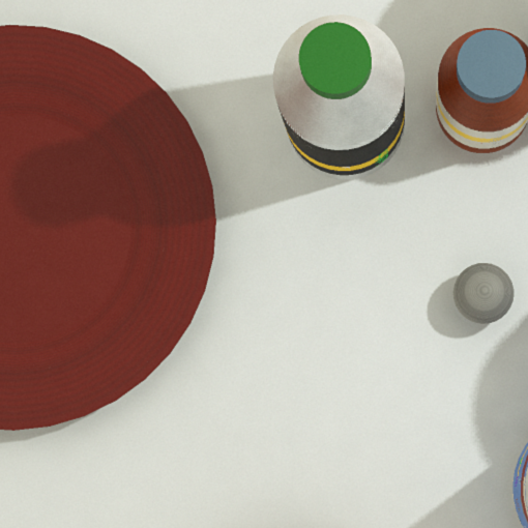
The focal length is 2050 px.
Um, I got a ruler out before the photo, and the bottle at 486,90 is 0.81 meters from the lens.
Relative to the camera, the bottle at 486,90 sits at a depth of 0.81 meters.
